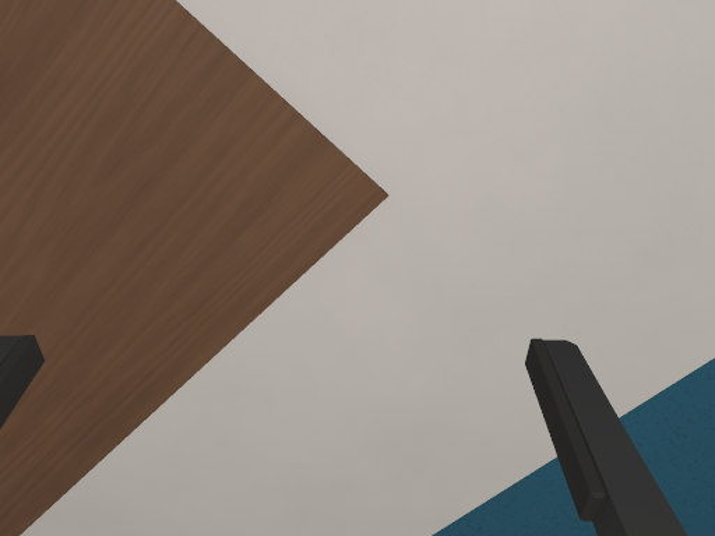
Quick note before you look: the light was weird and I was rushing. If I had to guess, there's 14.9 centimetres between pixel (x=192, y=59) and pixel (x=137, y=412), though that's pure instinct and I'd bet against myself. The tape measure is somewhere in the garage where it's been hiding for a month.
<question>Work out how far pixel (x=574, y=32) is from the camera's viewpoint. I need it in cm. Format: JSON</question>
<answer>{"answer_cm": 13.7}</answer>
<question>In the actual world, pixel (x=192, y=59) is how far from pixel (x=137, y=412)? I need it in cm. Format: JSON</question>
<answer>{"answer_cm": 12.8}</answer>
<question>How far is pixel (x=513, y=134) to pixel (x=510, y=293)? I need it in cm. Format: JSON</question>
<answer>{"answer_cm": 5.2}</answer>
